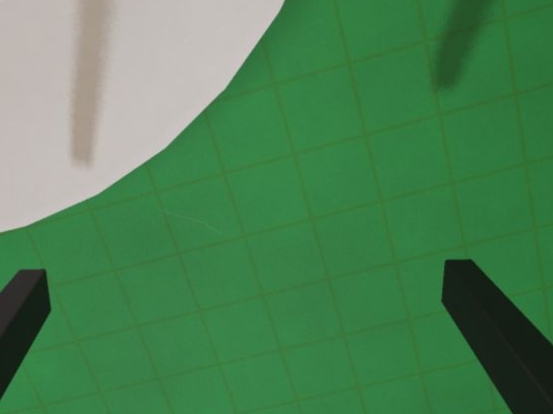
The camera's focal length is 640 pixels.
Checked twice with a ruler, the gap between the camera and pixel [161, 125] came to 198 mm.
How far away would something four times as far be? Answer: Going by the figure you gave, it's 792 mm.
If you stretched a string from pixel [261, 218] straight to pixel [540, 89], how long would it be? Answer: 108 mm
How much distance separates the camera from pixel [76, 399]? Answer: It's 271 mm away.
